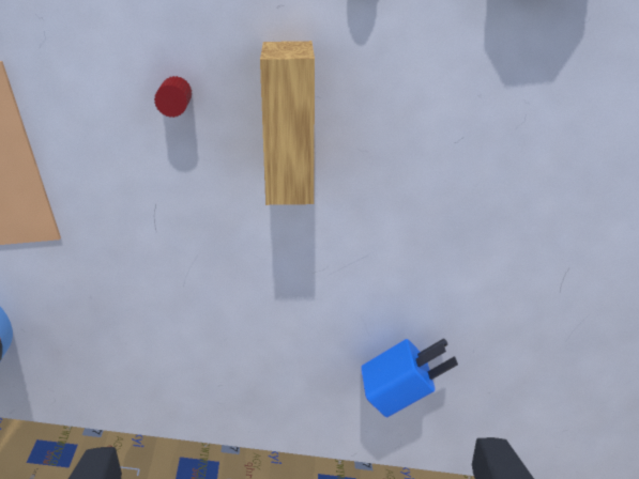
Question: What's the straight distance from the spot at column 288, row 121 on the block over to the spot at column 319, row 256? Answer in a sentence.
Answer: My estimate is 9.8 cm.

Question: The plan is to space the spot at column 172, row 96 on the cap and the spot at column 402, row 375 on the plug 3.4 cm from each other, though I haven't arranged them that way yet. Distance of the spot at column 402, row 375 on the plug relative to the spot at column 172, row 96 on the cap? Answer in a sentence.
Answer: They're about 19.7 cm apart.

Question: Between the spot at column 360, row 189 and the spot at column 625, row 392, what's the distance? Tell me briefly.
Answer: Looks like 22.9 cm.

